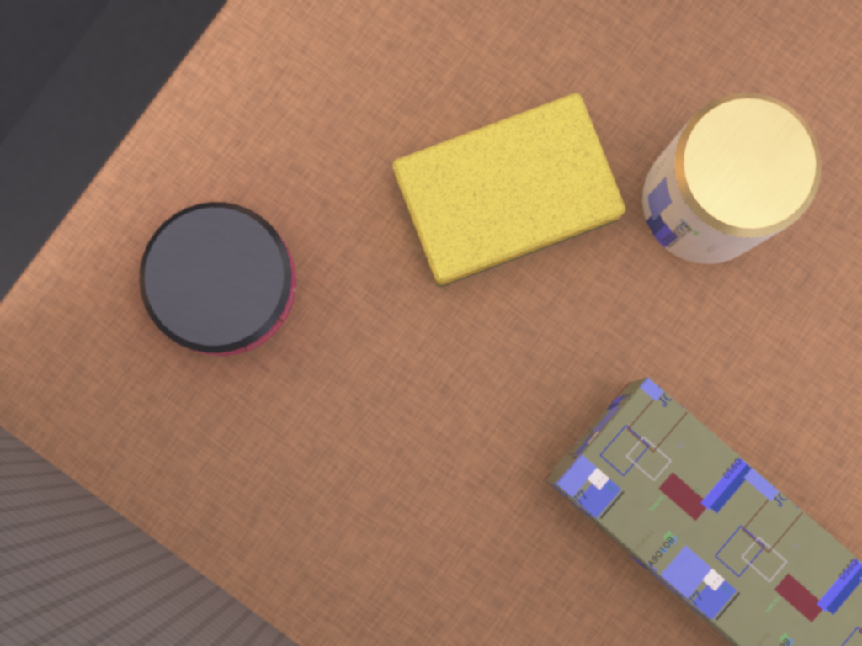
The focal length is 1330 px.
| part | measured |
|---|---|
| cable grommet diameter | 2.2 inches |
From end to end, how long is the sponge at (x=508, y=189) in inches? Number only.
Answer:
4.5
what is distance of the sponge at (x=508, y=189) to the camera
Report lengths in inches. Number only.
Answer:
29.6
